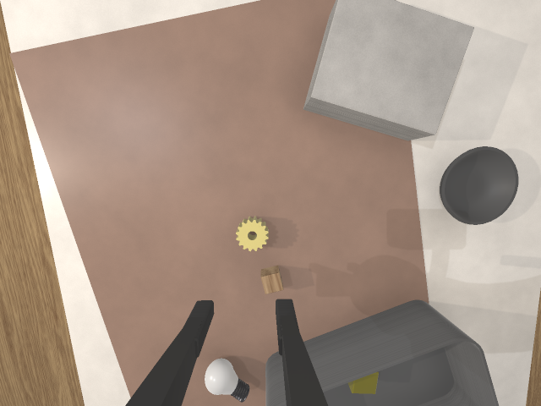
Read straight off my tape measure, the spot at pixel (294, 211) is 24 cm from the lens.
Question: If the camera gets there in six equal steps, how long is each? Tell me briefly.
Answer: It works out to 4 cm.

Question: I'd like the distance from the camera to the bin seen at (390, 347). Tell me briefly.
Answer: The camera is 21.6 cm from the bin seen at (390, 347).

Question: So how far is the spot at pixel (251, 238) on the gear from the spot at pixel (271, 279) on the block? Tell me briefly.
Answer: It comes to 4.8 cm.

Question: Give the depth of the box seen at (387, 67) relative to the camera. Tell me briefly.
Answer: 18.4 cm from the camera.

